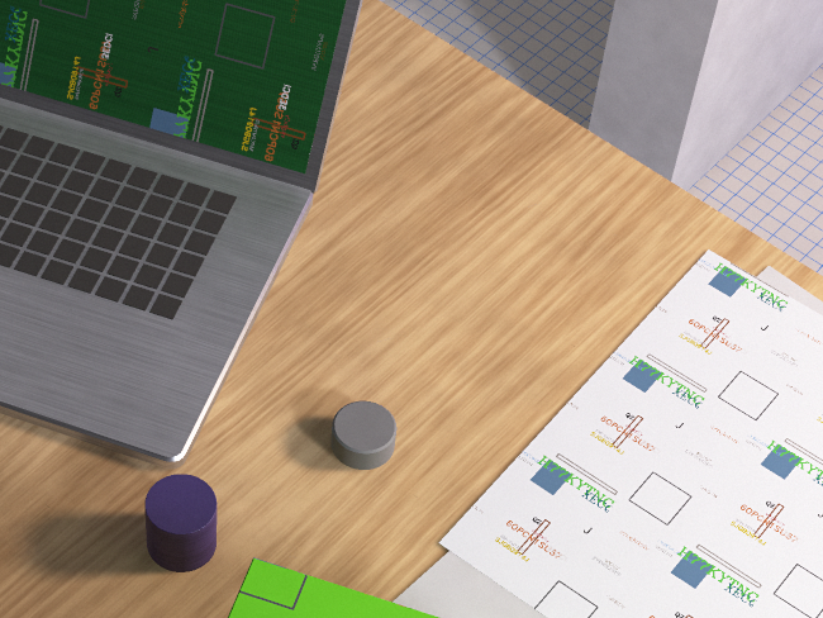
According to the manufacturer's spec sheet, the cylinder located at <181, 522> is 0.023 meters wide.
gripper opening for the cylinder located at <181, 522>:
0.023 meters
